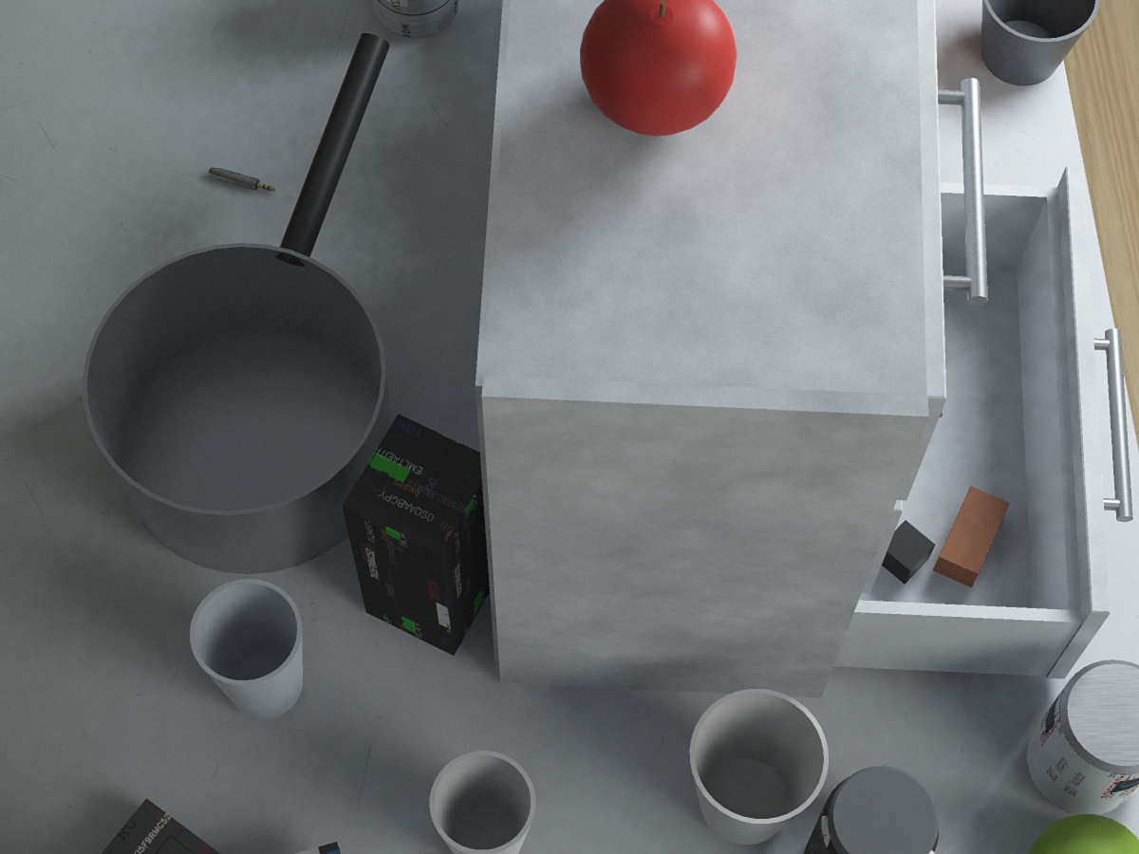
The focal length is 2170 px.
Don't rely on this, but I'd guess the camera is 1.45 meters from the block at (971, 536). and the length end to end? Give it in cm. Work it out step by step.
Depth ≈ 147.9 cm
Edges: (952, 578), (989, 495)
Apparent size = √((989 - 952)² + (578 - 495)²) = 91 px
Actual size = depth · apparent size / focal length = 147.9 · 91 / 2170 = 6.2 cm
